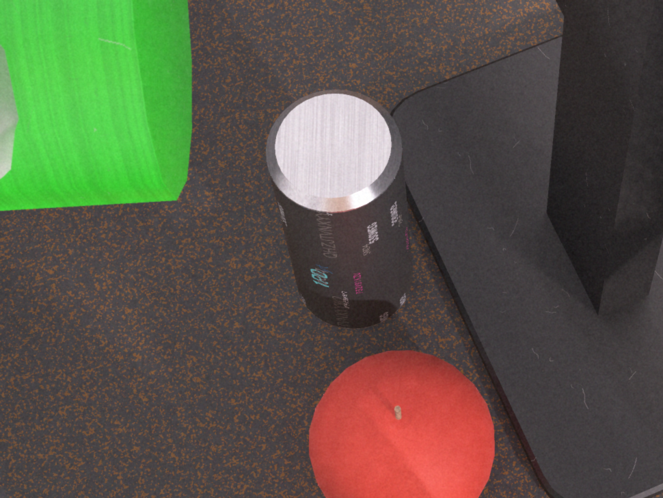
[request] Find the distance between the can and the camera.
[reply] 26.4 inches
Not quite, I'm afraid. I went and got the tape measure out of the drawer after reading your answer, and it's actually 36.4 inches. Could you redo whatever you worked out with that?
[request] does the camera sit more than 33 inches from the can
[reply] yes
